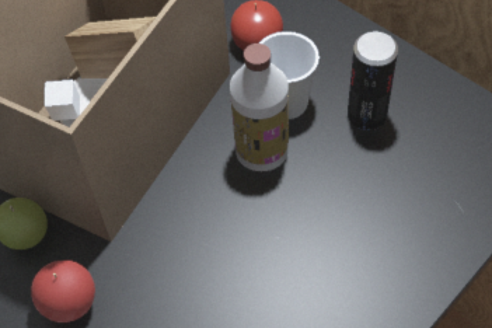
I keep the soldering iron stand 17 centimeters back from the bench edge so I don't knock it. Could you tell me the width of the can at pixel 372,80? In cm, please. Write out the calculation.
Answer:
Distance ≈ 103.5 cm
Edge pixels: (351, 79), (392, 83)
Apparent size = √((392 − 351)² + (83 − 79)²) = 41 px
Focal length ≈ 850 px
Real size = distance × apparent size / focal length = 103.5 × 41 / 850 = 5.0 cm
